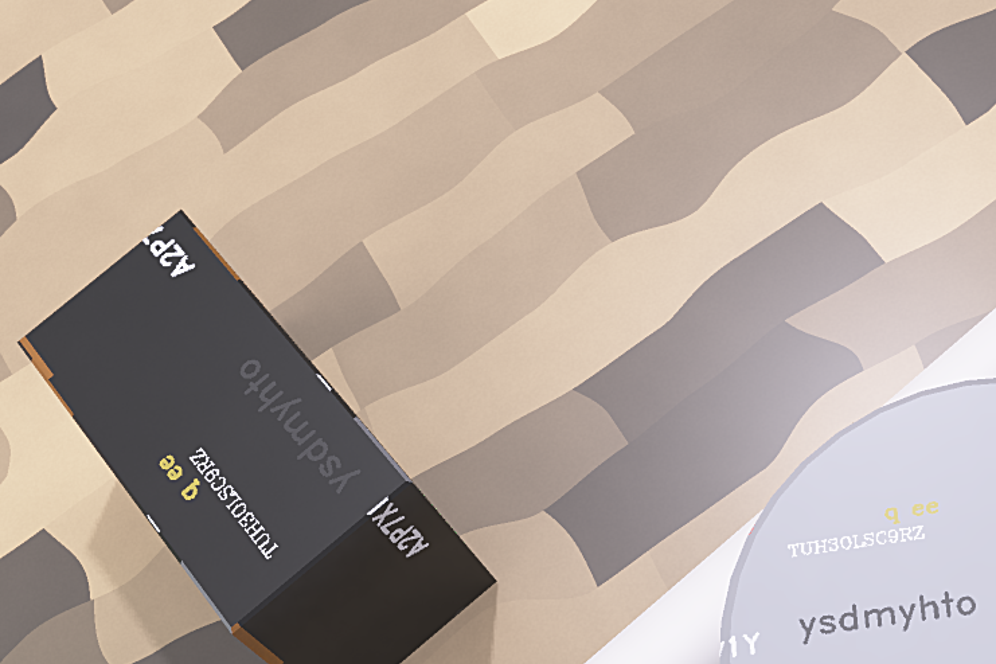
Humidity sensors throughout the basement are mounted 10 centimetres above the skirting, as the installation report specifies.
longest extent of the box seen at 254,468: 11 centimetres
